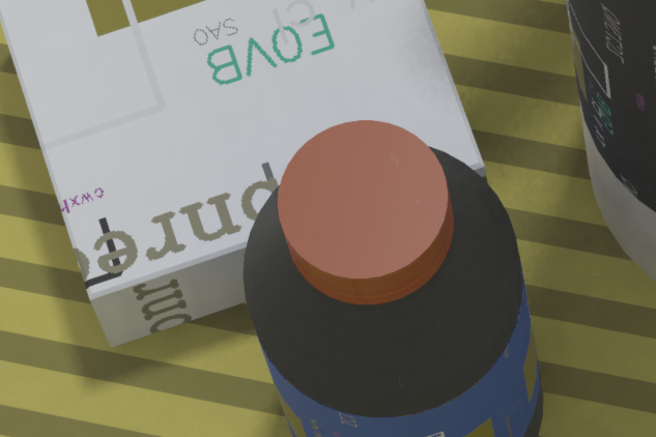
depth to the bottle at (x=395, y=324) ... 30.1 in
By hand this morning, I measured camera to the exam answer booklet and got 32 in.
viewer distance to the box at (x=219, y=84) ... 33.6 in
